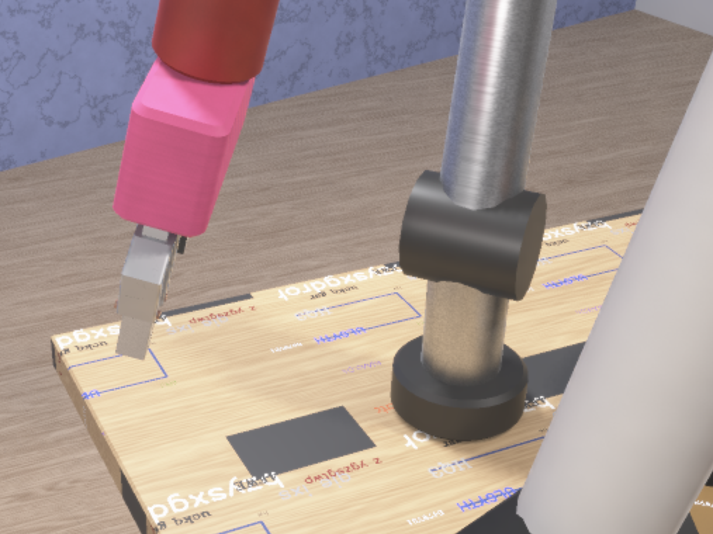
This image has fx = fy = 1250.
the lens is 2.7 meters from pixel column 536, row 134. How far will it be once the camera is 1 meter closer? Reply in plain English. That comes to 1.7 meters.
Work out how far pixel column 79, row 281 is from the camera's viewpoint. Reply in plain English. That's 2.073 meters.
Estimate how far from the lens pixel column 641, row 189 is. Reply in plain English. That's 2.481 meters.
